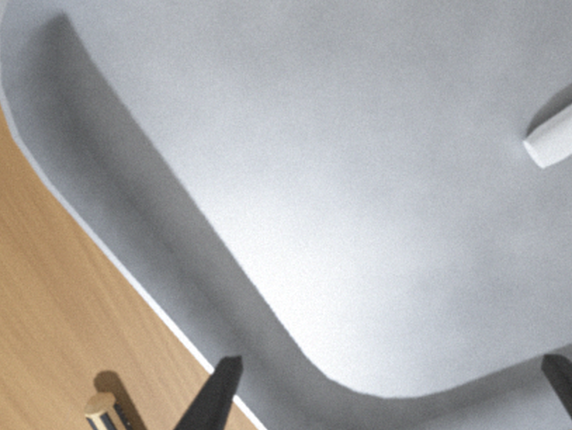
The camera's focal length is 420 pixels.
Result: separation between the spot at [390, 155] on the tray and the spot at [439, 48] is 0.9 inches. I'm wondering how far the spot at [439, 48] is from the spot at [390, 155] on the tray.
0.9 inches
